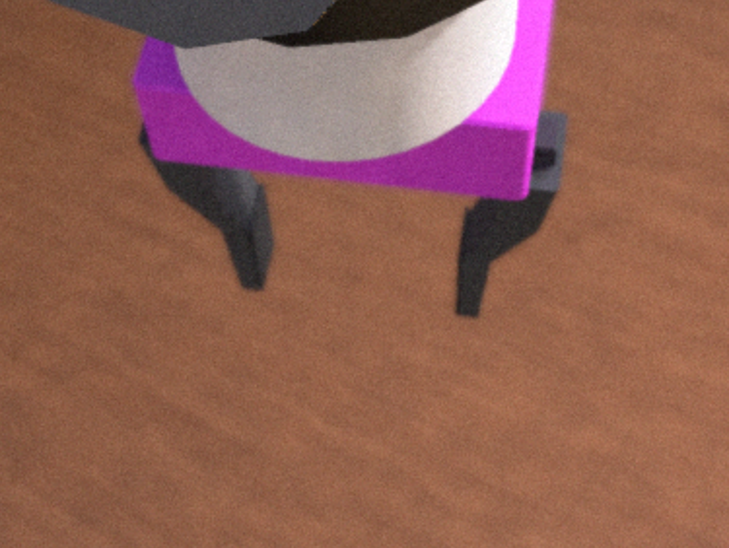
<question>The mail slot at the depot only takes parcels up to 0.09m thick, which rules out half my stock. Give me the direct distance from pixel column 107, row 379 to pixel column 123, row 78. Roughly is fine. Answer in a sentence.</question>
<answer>They're about 0.63m apart.</answer>
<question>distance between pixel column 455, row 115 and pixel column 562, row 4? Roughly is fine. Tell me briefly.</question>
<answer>Estimated: 2.04m.</answer>
